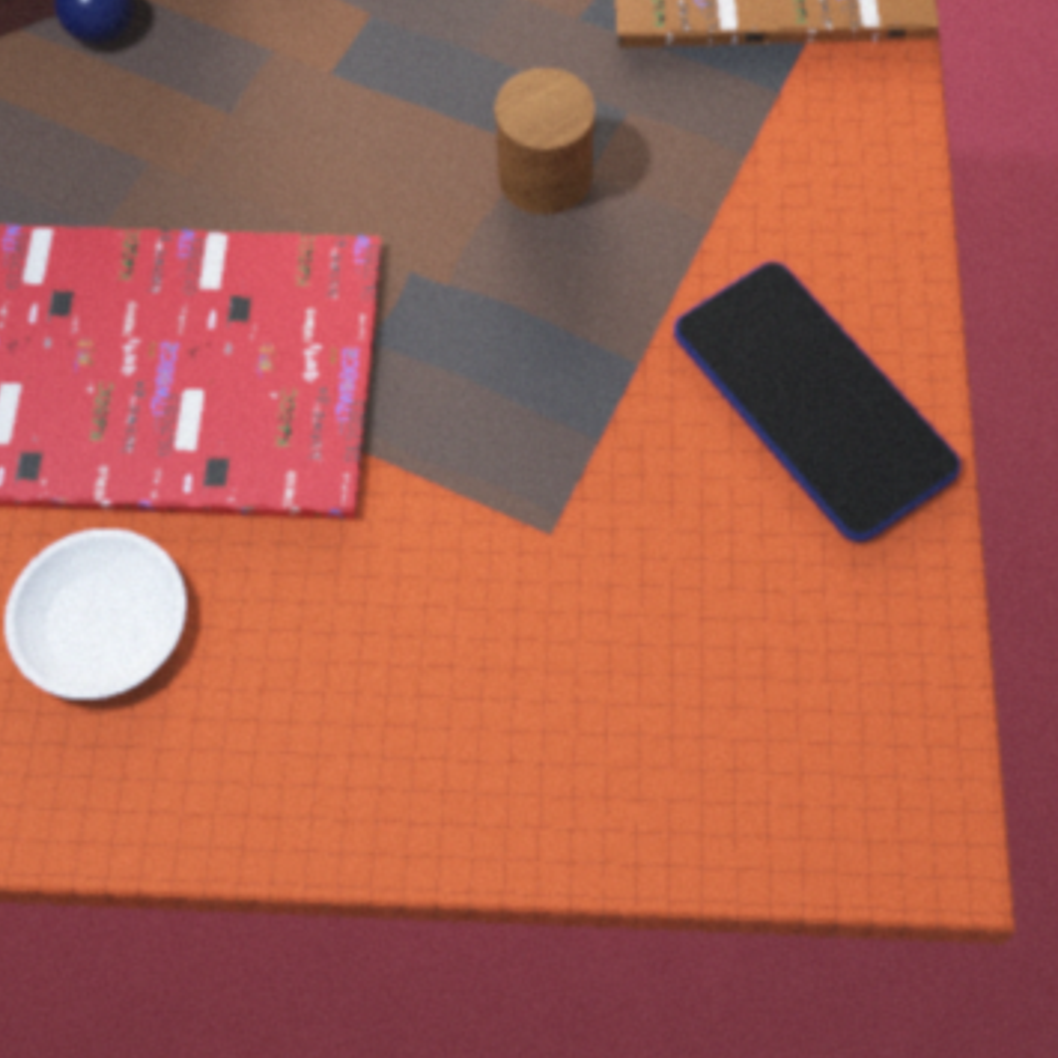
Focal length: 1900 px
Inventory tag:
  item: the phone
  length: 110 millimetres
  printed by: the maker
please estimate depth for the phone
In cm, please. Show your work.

Actual span = 11.0 cm (as stated)
Edge pixels: (723, 289), (912, 509)
Apparent span = √((912 - 723)² + (509 - 289)²) = 290 px
Depth = focal length · actual span / apparent span = 1900 · 11.0 / 290 = 72.1 cm
